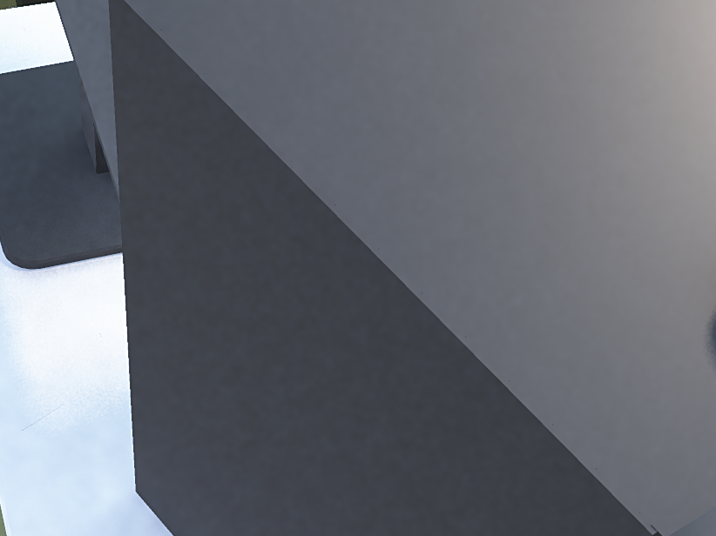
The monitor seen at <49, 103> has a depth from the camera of 2.4 m.
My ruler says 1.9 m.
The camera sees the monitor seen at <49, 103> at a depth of 1.9 m.
